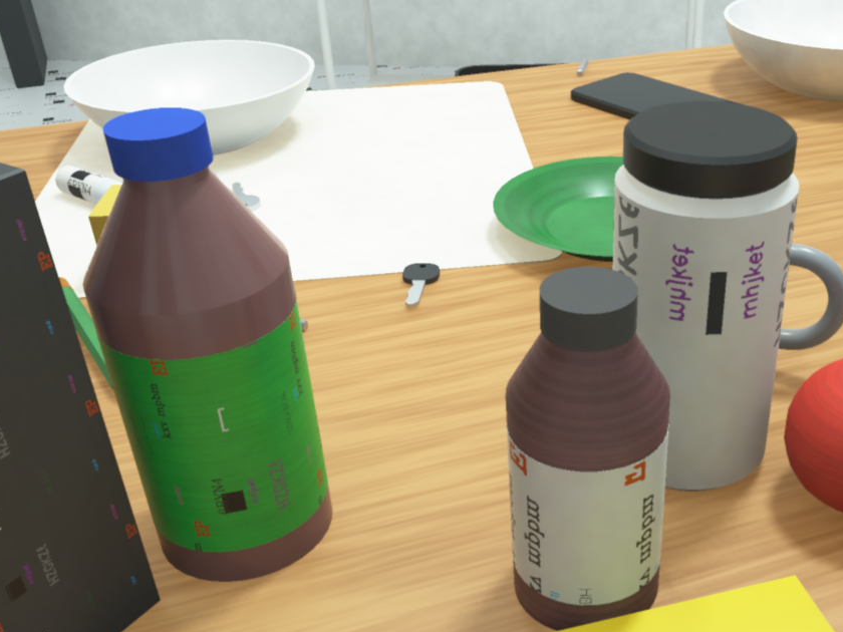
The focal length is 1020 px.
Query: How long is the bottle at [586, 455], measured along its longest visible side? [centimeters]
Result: 12.3 cm
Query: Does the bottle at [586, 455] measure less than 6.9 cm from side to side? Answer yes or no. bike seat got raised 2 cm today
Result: Yes
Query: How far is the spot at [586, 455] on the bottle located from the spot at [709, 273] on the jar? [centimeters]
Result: 8.8 cm
